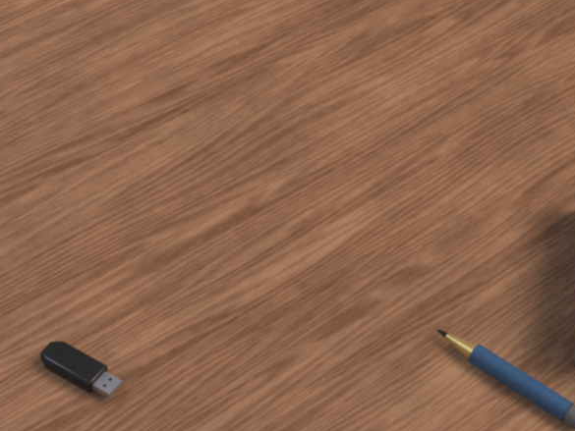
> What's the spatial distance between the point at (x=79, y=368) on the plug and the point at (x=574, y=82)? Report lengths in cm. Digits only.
43
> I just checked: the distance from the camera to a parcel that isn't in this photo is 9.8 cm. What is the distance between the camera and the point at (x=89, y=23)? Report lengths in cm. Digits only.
101
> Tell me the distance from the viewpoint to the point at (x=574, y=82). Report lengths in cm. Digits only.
99
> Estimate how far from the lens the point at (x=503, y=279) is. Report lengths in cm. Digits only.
85
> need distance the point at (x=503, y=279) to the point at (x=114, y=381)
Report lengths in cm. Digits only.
25
